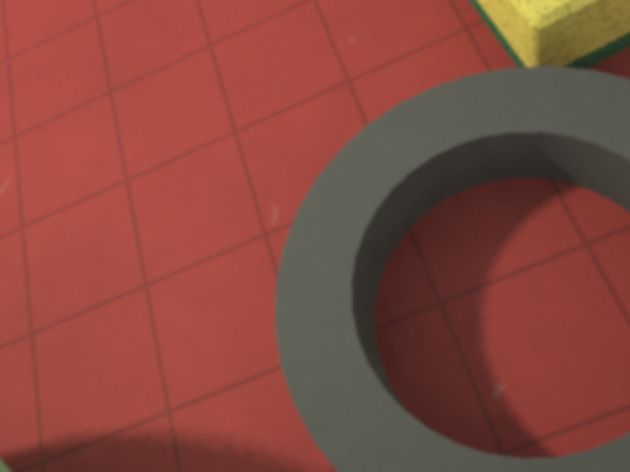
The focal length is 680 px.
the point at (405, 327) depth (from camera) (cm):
17.7
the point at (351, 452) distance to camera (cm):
14.5
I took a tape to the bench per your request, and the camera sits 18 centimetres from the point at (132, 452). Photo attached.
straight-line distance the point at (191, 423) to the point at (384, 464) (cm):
6.2
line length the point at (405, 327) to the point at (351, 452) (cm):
4.1
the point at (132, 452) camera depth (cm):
18
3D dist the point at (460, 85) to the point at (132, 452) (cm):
12.7
